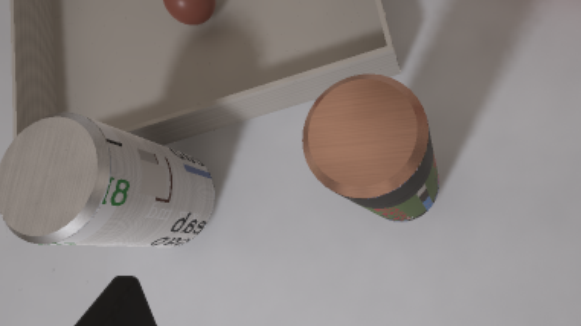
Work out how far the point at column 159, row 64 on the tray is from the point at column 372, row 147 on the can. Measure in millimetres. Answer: 274mm
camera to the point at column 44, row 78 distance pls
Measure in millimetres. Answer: 413mm
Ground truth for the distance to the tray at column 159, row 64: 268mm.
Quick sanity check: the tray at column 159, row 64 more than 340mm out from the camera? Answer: no
